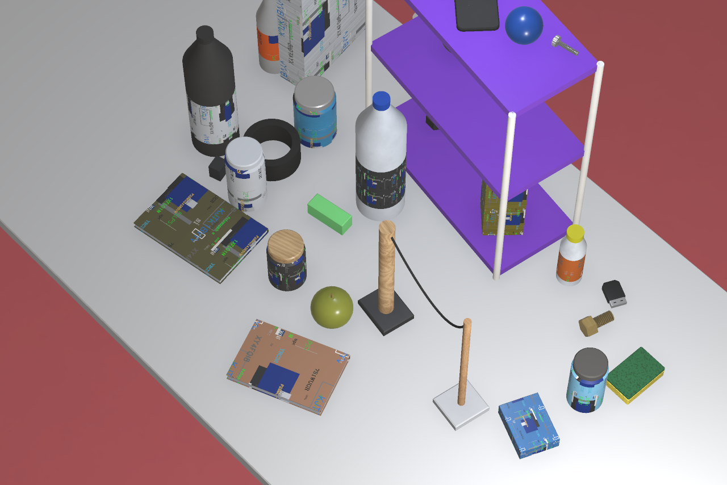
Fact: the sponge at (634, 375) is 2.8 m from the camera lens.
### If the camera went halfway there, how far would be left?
That comes to 1.4 m.

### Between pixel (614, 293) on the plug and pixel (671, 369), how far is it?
Straight line: 0.13 m.

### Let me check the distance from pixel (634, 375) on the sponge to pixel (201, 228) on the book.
Straight line: 0.63 m.

